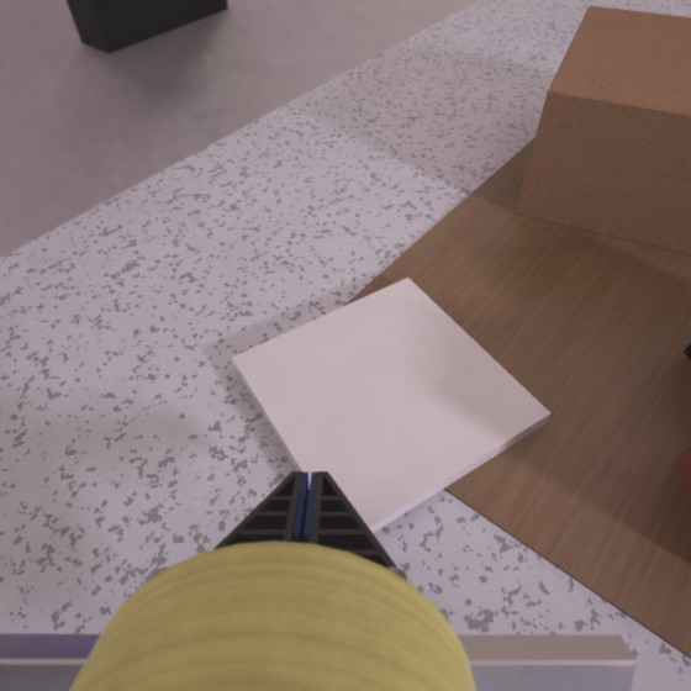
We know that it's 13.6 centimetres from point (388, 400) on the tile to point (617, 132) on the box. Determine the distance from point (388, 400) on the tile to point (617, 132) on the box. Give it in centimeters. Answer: 13.6 centimetres.
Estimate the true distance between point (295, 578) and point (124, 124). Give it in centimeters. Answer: 211.4 centimetres.
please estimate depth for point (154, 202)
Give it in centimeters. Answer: 25.4 centimetres.
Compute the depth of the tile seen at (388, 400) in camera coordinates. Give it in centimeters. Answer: 16.7 centimetres.
